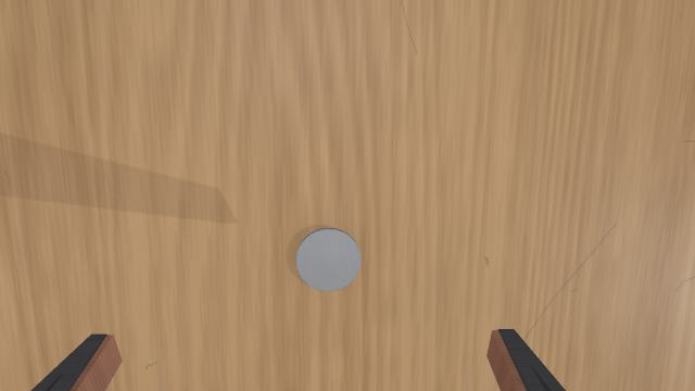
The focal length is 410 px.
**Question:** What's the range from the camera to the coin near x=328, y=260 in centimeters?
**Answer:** 15.6cm

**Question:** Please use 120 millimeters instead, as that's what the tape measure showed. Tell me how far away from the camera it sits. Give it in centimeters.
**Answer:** 12cm

